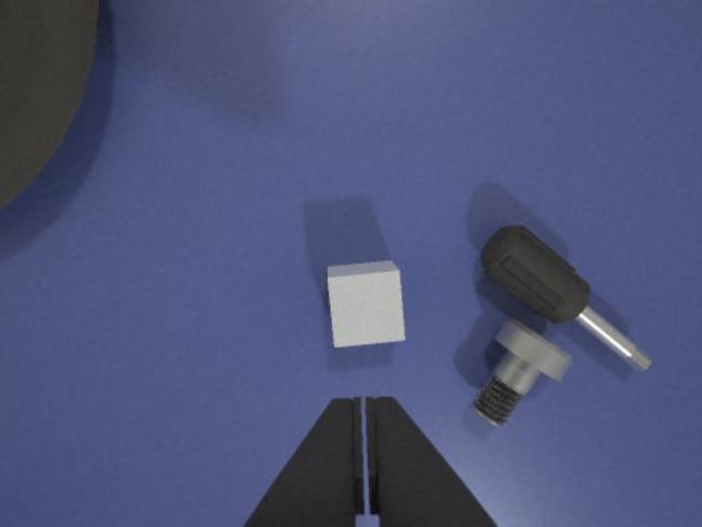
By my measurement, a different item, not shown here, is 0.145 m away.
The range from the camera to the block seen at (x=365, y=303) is 0.203 m.
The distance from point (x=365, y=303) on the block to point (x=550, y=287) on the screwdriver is 0.074 m.
